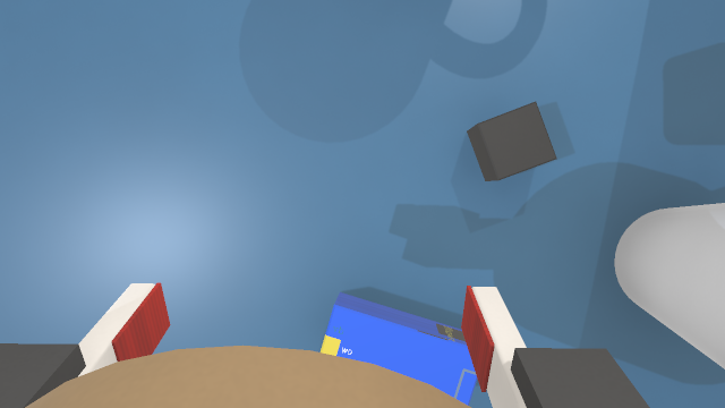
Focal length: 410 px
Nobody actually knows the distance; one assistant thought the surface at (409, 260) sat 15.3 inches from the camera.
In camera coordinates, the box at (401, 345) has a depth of 6.8 inches.
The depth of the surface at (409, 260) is 7.6 inches.
